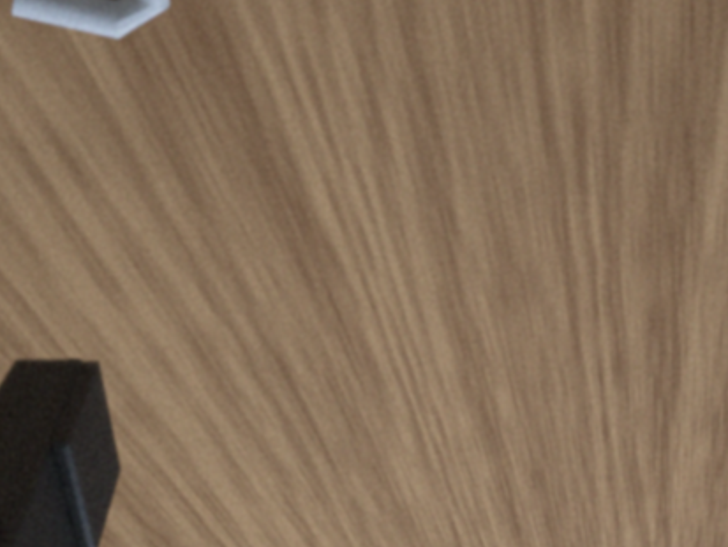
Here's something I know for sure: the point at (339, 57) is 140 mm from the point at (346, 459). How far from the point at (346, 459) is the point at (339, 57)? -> Straight line: 140 mm.
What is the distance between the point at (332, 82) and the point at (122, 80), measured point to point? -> It comes to 40 mm.
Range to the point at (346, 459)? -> The depth is 267 mm.
